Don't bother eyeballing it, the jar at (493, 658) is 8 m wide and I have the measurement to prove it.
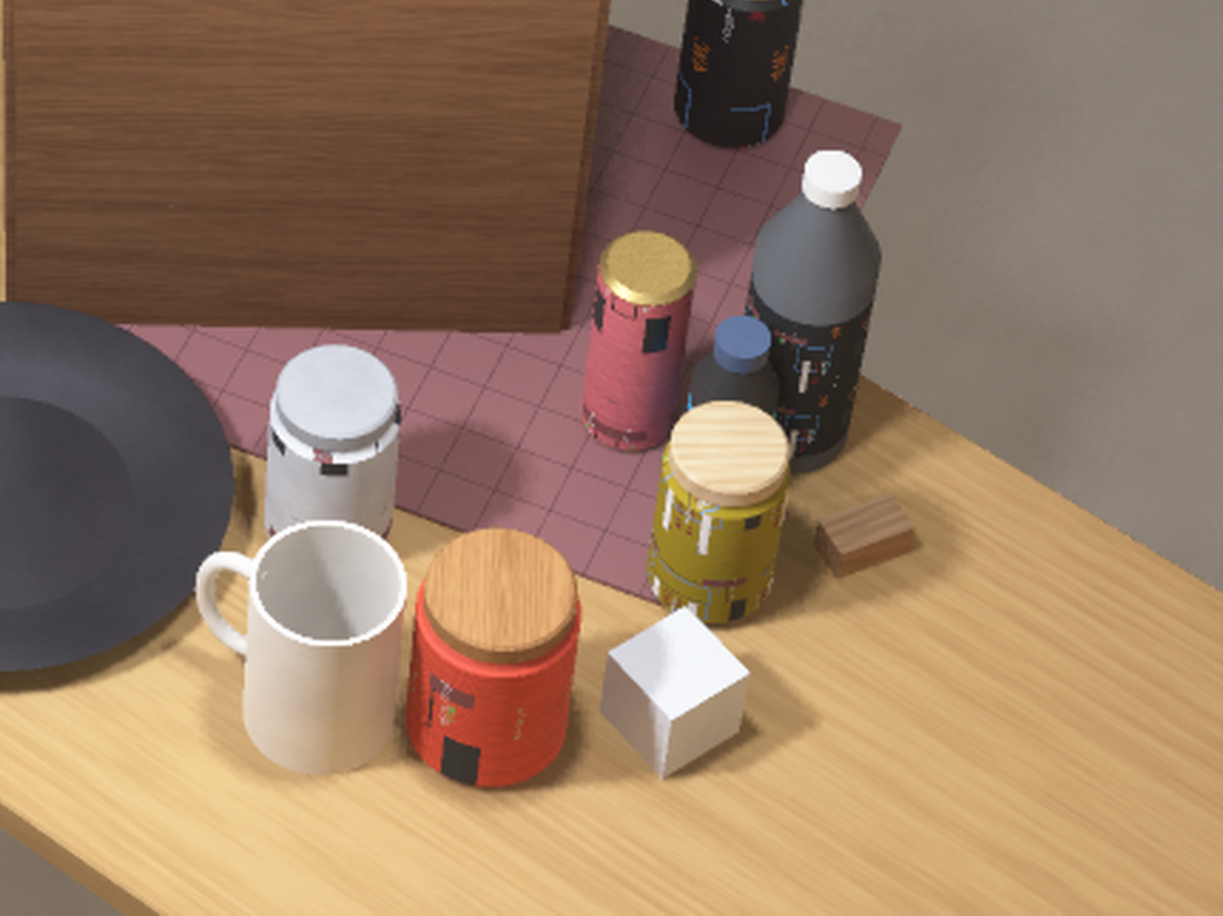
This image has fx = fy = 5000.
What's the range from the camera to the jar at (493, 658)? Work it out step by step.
8 m can't be right, so I'll go by the picture.
True size ≈ 8.4 cm
Endpoints: (413, 647), (573, 668)
Apparent size = √((573 − 413)² + (668 − 647)²) = 161 px
Depth = focal length × true size ÷ apparent size = 5000 × 8.4 ÷ 161 = 260.9 cm
